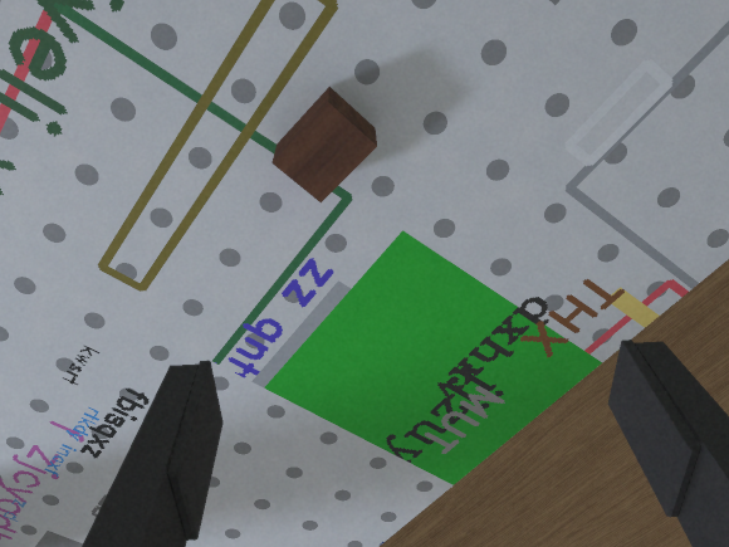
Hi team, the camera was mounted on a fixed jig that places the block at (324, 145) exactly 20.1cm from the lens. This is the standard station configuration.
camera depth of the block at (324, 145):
20.1cm
